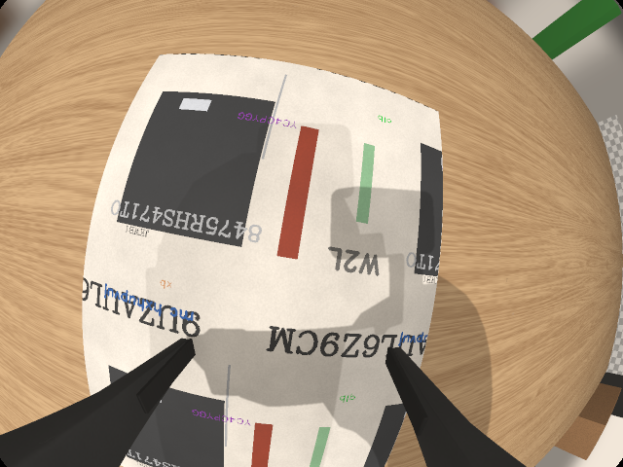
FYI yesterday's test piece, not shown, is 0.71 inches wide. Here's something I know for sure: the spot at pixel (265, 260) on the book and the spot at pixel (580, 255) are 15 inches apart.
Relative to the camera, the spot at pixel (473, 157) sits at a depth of 5 inches.
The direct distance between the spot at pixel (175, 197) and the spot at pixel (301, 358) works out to 3 inches.
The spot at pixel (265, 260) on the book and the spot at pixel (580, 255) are 15 inches apart.
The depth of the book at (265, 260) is 3 inches.
